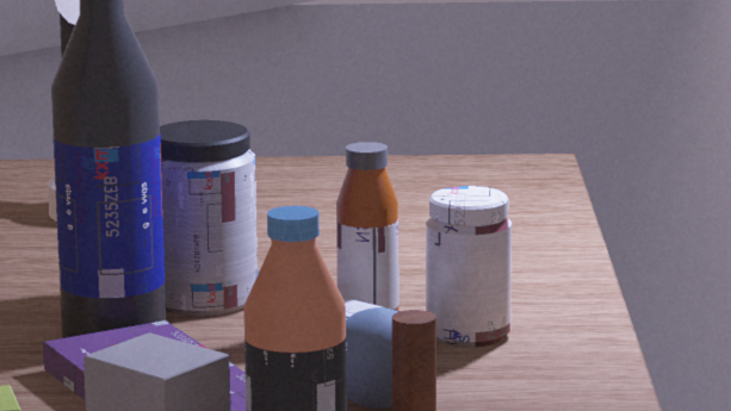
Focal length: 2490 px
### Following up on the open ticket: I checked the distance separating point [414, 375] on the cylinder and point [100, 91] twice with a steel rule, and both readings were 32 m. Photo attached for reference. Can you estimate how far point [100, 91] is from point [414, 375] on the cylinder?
32 m can't be right. It looks like about 32 centimeters.

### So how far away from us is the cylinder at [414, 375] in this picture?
~158 centimeters

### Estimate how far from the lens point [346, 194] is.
~178 centimeters

